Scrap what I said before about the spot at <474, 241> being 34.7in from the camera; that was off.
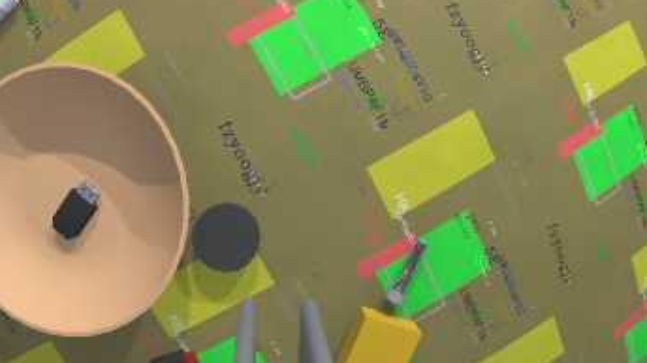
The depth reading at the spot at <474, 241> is 11.6in.
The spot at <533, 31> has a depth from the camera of 11.2in.
